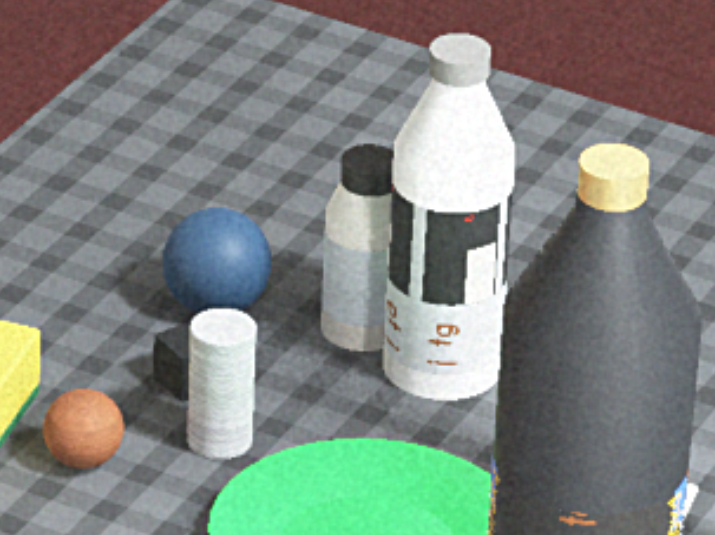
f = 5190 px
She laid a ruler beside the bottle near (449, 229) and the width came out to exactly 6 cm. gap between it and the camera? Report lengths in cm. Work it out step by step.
Real span = 6.0 cm (your figure)
Edges: (390, 212), (508, 220)
Span in pixels = √((508 - 390)² + (220 - 212)²) = 118 px
Distance from the camera = focal length · real span / span in pixels = 5190 · 6.0 / 118 = 263.9 cm
